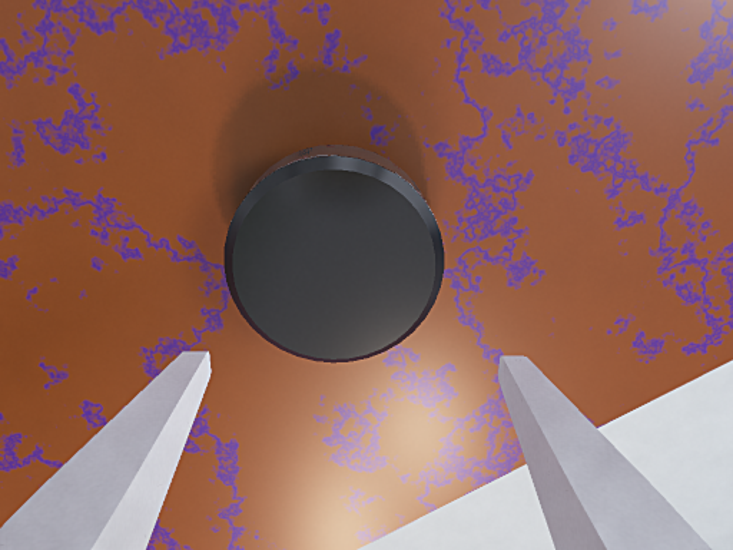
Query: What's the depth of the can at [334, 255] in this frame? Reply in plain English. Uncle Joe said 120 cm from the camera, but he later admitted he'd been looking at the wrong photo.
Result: Seen from the camera, the can at [334, 255] lies at a depth of 21.1 cm.
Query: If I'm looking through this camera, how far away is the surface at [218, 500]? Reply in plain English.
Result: The camera depth at the surface at [218, 500] is 29.6 cm.
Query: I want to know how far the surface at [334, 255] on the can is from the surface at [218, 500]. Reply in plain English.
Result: From the surface at [334, 255] on the can to the surface at [218, 500] it is 16.6 cm.
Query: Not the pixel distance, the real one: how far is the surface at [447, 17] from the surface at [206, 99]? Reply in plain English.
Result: The 3D distance between the surface at [447, 17] and the surface at [206, 99] comes to 9.9 cm.
